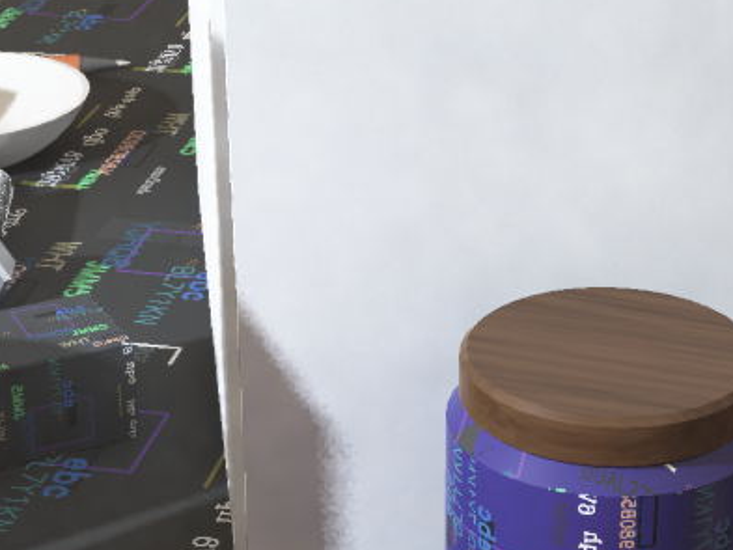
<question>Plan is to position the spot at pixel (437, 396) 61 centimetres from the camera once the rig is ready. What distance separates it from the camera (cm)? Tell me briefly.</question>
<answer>Around 64.3 centimetres.</answer>
